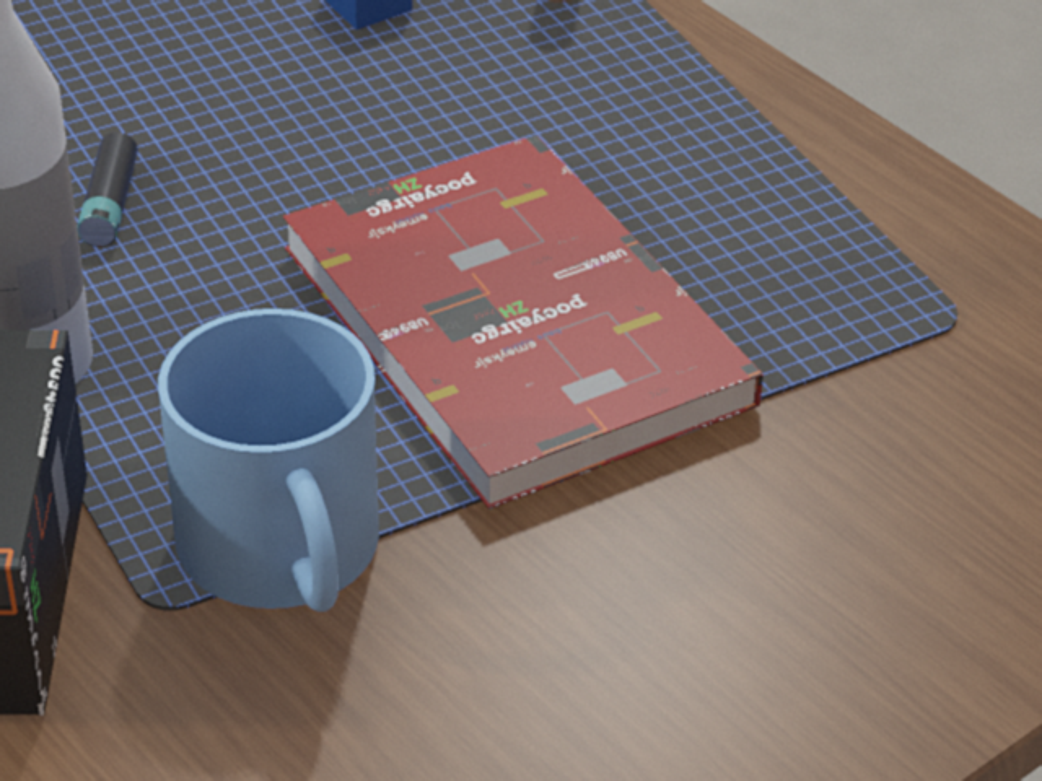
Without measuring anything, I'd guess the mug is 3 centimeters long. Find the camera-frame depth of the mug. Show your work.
Actual size ≈ 11.8 cm
Opposite edges: (264, 309), (274, 607)
Apparent size = sqrt((274 - 264)^2 + (607 - 309)^2) = 298 px
Focal length ≈ 2600 px
Distance = focal length * actual size / apparent size = 2600 * 11.8 / 298 = 103.0 cm
